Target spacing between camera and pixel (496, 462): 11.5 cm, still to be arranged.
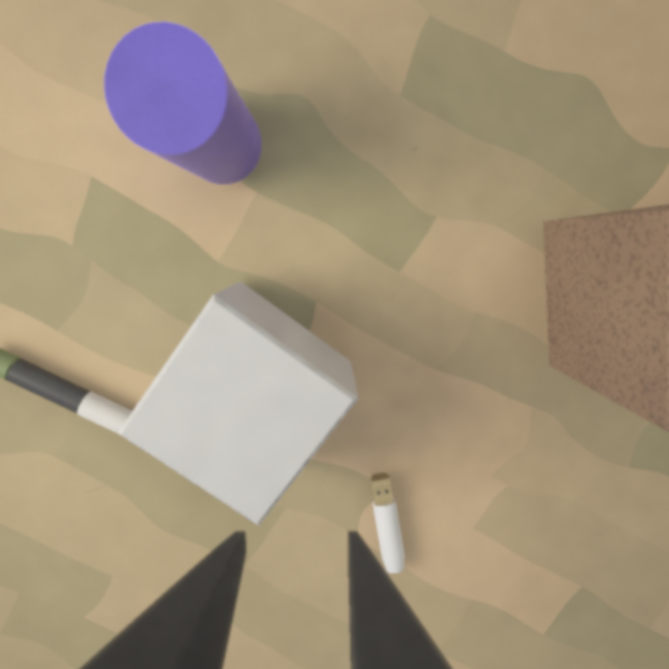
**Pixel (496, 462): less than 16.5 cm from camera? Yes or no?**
no

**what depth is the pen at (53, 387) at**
The pen at (53, 387) has a depth from the camera of 21.6 cm.

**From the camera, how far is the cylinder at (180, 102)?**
The camera sees the cylinder at (180, 102) at a depth of 13.7 cm.

